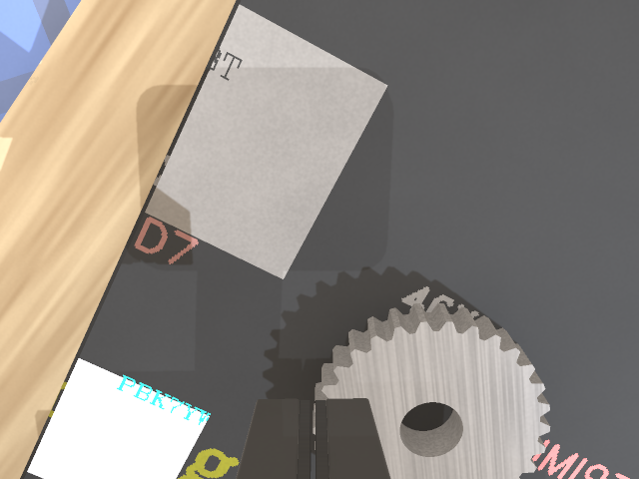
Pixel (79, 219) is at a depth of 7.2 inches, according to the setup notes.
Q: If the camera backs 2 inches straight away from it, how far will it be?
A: That would be 9.2 inches.
